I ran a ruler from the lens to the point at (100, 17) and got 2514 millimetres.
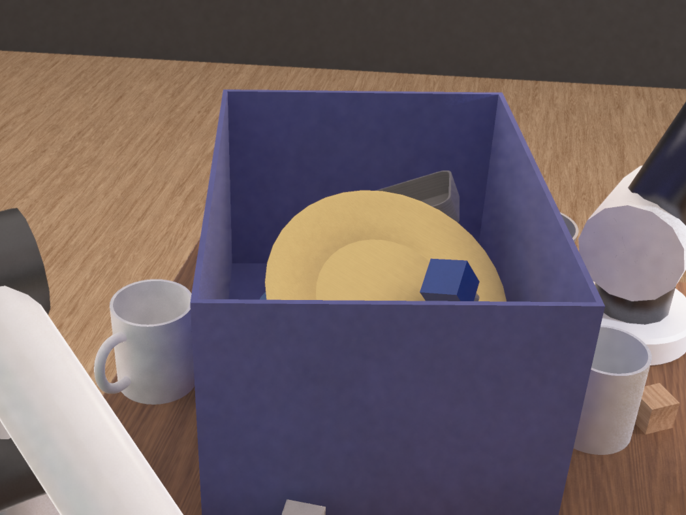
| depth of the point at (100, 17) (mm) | 2514 |
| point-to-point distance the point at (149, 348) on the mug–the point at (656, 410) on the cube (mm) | 360 |
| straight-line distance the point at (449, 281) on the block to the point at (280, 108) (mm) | 235 |
